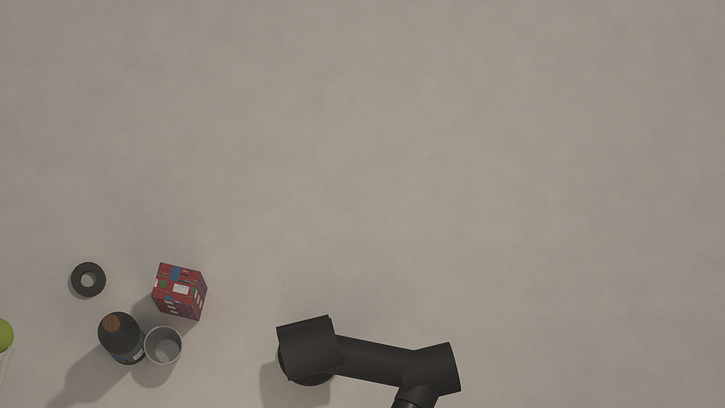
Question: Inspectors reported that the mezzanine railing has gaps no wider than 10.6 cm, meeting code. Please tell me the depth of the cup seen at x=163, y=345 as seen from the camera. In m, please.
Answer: 4.11 metres

